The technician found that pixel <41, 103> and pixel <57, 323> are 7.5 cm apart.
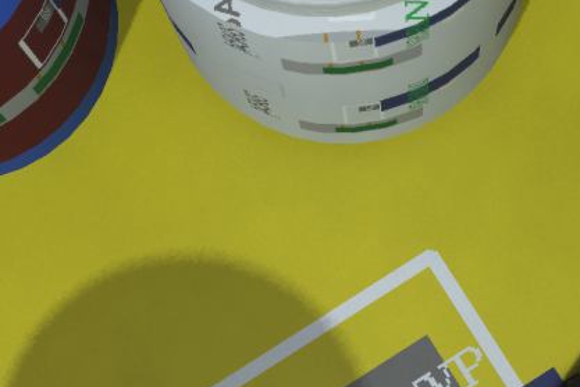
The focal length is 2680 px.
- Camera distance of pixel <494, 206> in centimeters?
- The distance from the camera to pixel <494, 206> is 72.1 cm.
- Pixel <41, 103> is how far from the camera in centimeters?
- The scene depth at pixel <41, 103> is 67.4 cm.
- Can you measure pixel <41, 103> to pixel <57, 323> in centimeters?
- Measured point to point, pixel <41, 103> and pixel <57, 323> are 7.5 cm apart.
